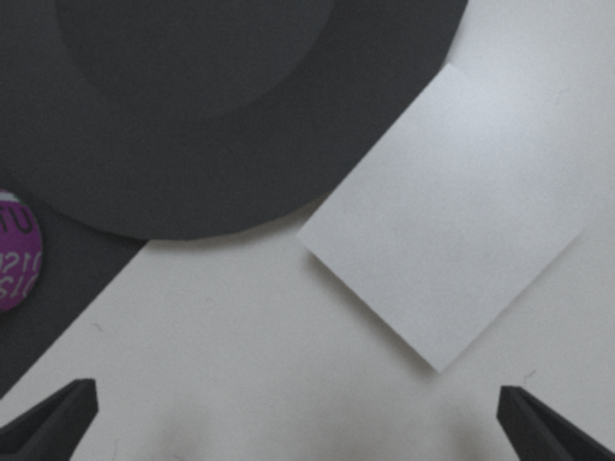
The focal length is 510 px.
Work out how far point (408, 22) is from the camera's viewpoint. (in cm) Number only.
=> 16.4
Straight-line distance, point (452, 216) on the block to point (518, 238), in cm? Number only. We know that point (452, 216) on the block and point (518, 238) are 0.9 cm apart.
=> 0.9
